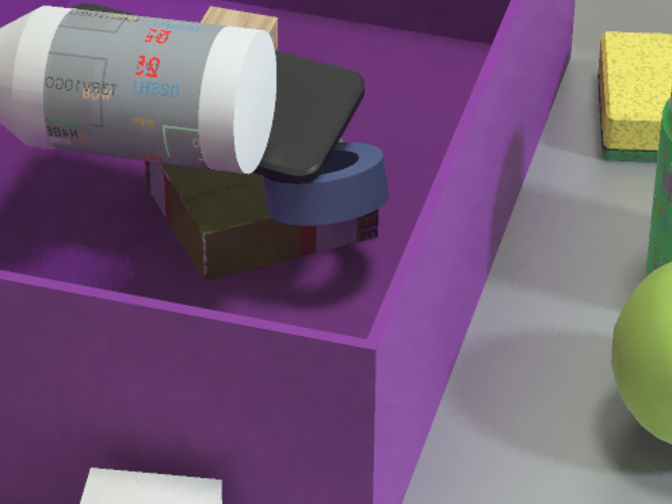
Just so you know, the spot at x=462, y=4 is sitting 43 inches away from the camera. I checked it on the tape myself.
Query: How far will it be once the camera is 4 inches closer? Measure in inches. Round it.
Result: 39 inches.
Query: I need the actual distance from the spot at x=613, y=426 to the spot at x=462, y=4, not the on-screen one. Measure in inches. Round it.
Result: Roughly 10 inches.
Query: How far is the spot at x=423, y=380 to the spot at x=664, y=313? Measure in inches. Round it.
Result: Roughly 3 inches.
